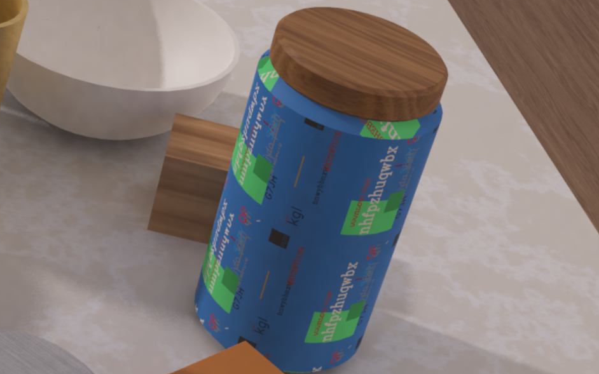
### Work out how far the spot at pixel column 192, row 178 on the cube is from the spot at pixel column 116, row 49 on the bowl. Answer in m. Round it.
That's roughly 0.17m.

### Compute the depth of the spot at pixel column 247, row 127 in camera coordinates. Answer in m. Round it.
It's 0.59m away.

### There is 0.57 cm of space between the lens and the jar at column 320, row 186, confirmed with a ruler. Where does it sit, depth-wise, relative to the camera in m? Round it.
Roughly 0.57m. The 0.57 cm figure must have the wrong number or unit.

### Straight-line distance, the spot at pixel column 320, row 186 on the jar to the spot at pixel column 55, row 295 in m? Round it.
0.15m or so.

